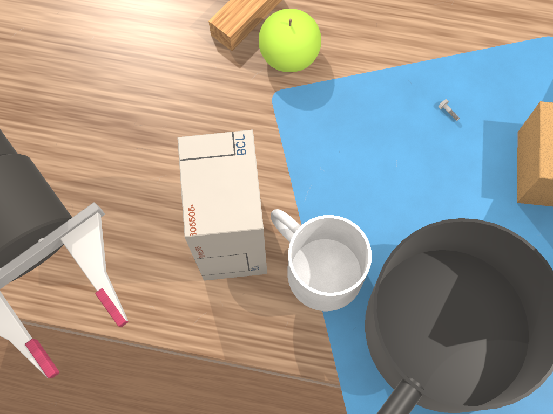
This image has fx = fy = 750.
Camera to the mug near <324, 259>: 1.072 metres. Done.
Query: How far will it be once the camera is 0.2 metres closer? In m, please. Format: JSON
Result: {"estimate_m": 0.872}
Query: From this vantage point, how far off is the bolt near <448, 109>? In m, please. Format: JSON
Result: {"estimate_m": 1.139}
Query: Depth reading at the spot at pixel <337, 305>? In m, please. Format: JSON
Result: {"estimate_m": 1.022}
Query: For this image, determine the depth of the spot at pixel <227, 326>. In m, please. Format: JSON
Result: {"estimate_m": 1.049}
